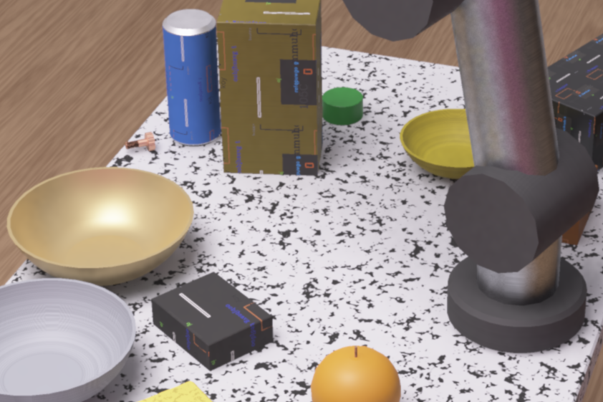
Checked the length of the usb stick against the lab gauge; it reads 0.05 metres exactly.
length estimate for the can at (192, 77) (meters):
0.14
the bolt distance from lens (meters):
1.84
